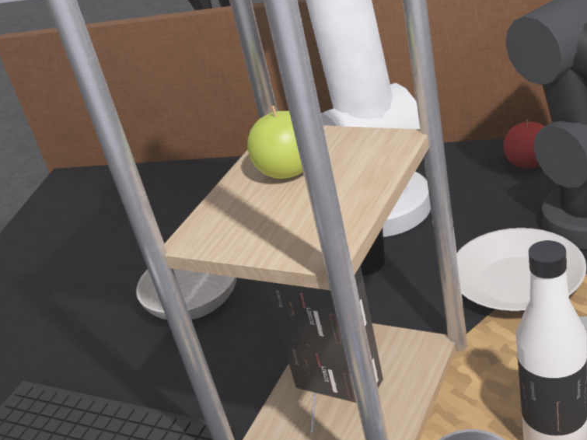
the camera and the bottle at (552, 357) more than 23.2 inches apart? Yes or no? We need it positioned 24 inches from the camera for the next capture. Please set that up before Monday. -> yes
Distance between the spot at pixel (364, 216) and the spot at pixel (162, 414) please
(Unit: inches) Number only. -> 15
